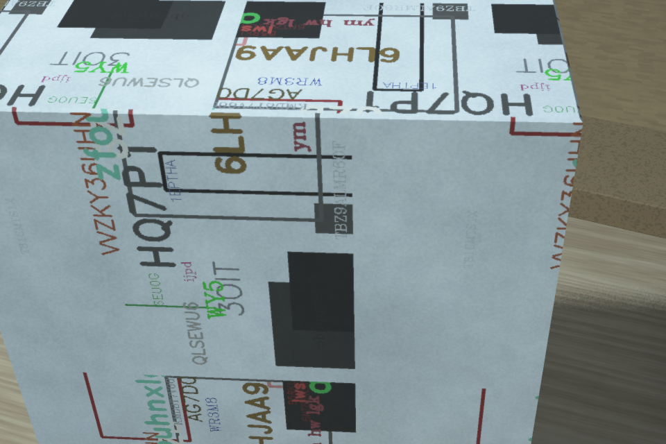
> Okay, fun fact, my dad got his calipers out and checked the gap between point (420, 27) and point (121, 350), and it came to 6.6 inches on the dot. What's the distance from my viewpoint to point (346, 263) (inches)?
13.4
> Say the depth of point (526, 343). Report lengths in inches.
14.1
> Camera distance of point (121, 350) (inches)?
14.8
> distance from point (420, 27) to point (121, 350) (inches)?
6.6
